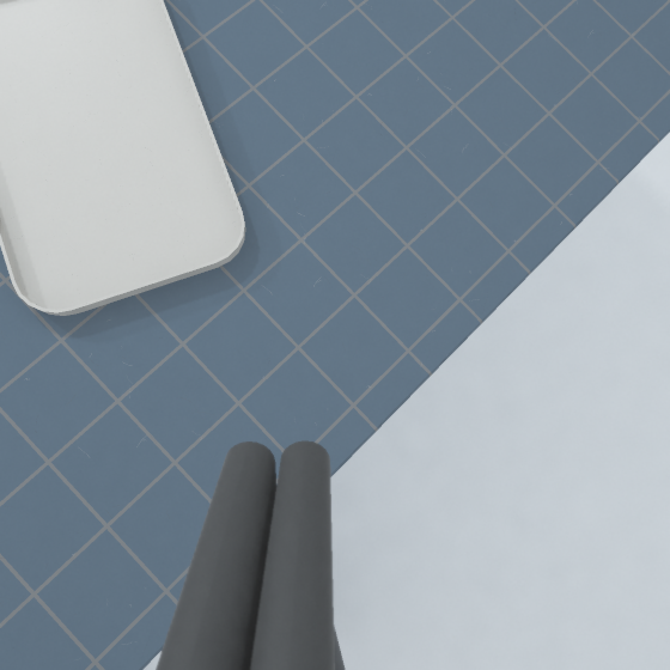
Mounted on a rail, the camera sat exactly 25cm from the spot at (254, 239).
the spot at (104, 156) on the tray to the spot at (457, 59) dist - 20.3cm.
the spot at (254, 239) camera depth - 25cm.
